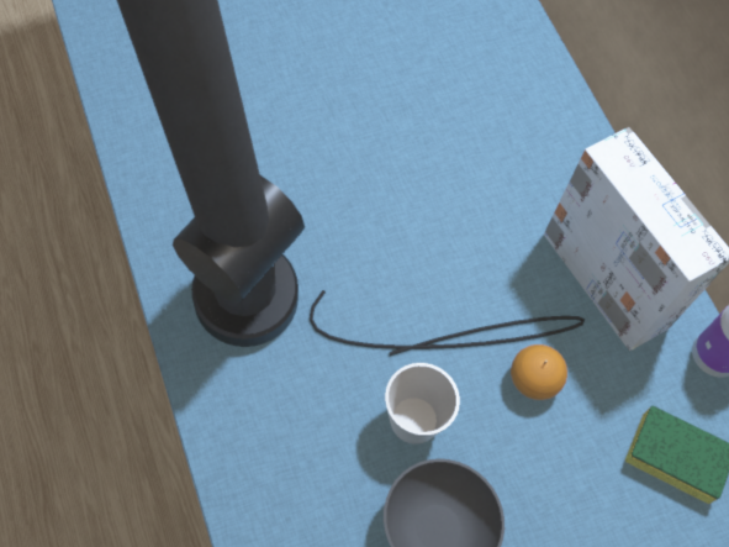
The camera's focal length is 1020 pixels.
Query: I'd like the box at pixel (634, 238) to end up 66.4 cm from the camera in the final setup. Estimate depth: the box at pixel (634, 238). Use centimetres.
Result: About 107.6 cm.
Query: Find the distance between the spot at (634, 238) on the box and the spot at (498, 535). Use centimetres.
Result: About 33.2 cm.
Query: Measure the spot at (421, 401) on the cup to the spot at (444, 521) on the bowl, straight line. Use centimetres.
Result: About 13.1 cm.
